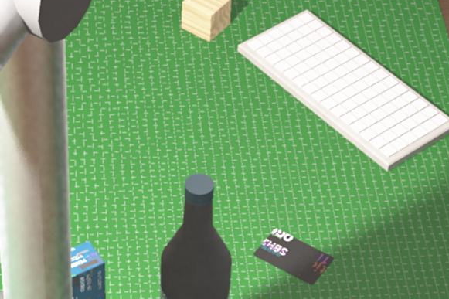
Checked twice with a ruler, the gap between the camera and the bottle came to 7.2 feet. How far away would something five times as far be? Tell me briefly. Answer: It works out to 36 feet.
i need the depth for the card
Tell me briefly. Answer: Depth: 8.5 feet.
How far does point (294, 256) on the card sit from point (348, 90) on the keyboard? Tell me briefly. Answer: 1.3 feet
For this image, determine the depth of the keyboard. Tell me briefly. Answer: The depth is 9.4 feet.
